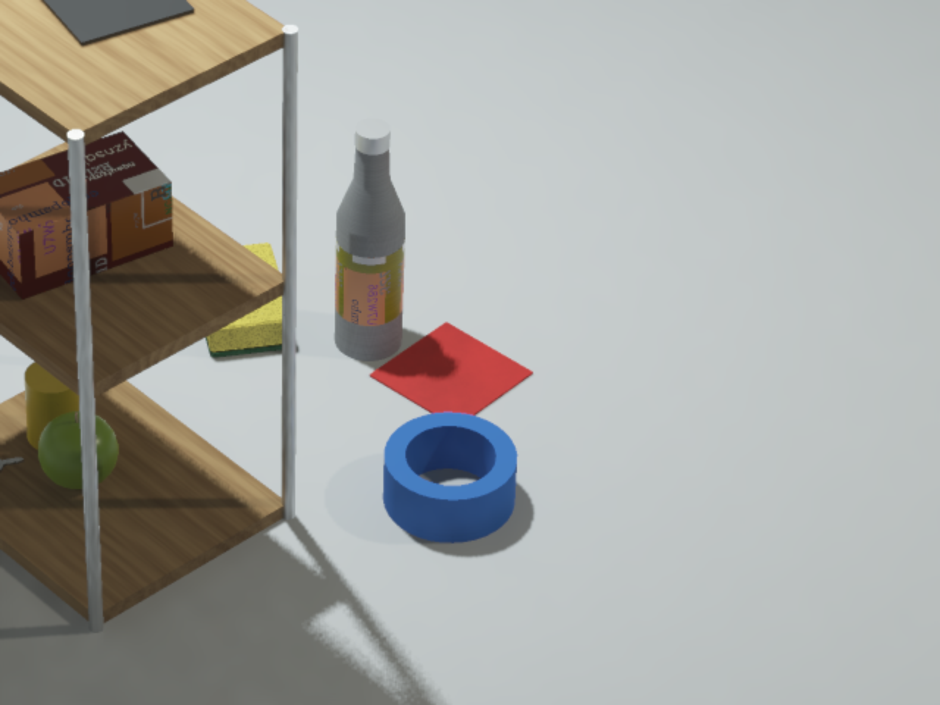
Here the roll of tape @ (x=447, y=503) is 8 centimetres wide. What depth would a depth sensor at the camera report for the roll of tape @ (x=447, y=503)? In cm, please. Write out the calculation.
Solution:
Real size ≈ 8.0 cm (as stated)
Opposite edges: (384, 478), (516, 478)
Size in pixels = 516 - 384 = 132 px
Focal length ≈ 3640 px
Depth = focal length · real size / size in pixels = 3640 · 8.0 / 132 = 220.6 cm
